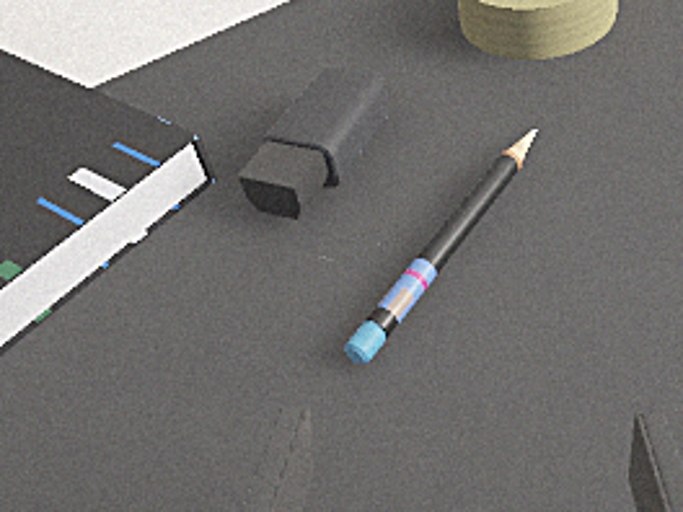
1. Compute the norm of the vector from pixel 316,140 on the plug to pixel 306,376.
I'd say 0.076 meters.
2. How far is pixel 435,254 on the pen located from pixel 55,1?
My estimate is 0.237 meters.
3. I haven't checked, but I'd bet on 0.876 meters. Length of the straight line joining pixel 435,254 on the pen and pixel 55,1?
About 0.237 meters apart.
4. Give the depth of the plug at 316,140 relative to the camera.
Depth: 0.272 meters.
